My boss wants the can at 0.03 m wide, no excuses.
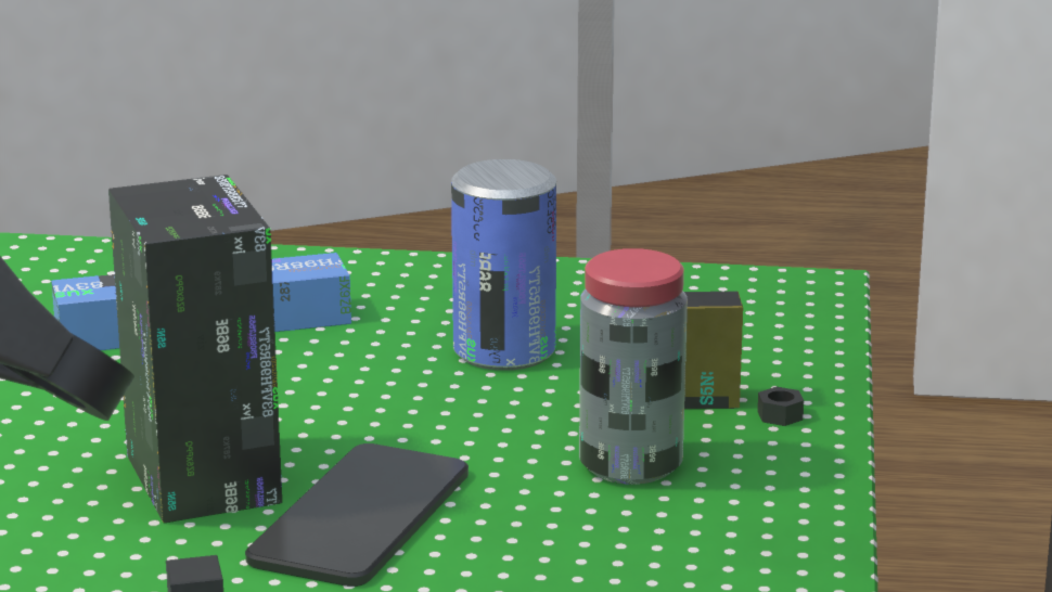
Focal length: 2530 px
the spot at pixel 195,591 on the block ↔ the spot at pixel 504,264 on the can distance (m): 0.36
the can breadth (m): 0.06
